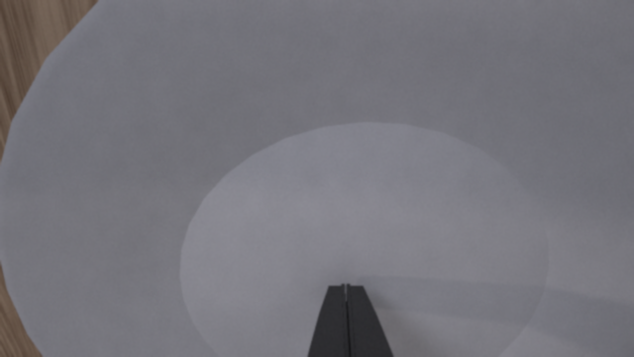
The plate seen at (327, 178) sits 12 cm from the camera.
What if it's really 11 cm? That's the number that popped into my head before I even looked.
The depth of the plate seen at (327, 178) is 12 cm.
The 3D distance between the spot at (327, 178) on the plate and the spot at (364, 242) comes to 3 cm.
